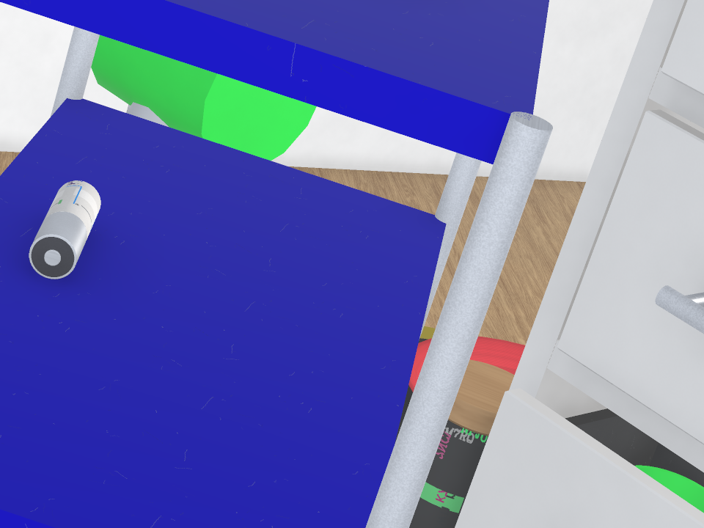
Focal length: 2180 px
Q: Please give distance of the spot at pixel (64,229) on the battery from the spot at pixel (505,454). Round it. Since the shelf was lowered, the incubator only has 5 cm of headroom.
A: Estimated: 30 cm.
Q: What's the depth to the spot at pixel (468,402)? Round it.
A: The spot at pixel (468,402) sits about 122 cm away.
